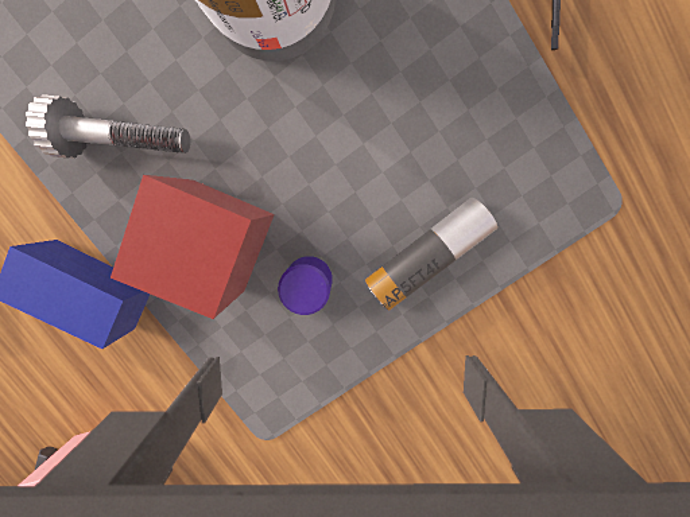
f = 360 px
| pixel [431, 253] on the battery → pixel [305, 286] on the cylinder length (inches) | 2.6 |
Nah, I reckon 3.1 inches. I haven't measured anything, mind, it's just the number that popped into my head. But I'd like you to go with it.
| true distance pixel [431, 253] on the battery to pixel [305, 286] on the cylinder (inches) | 2.6 |
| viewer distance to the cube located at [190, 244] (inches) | 6 |
